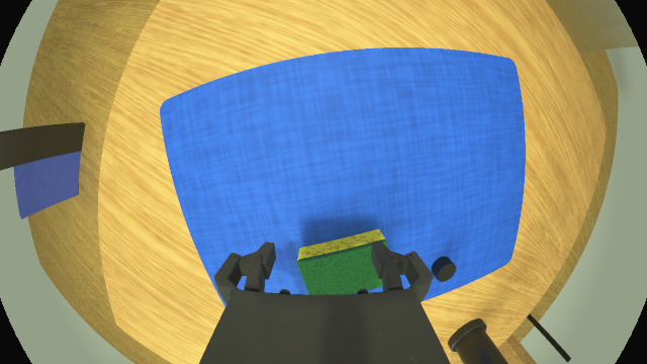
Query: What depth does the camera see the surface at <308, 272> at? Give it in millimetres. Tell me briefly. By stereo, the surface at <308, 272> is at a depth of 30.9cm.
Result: The answer is 309 millimetres.
